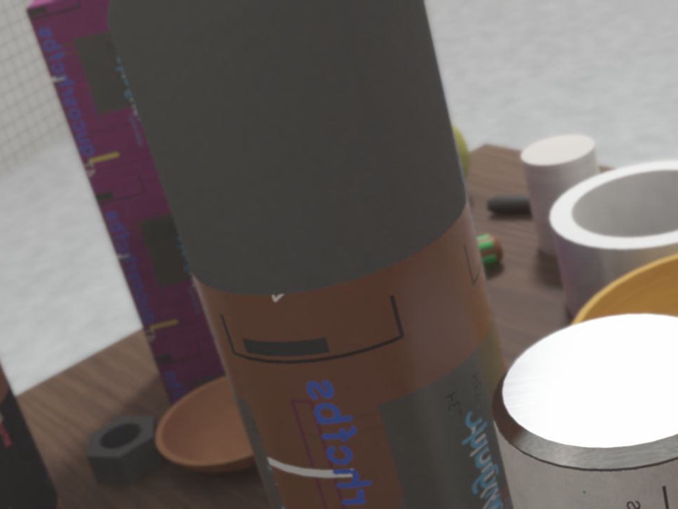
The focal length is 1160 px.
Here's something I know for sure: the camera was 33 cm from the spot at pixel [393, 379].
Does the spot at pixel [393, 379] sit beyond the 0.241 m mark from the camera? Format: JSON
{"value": true}

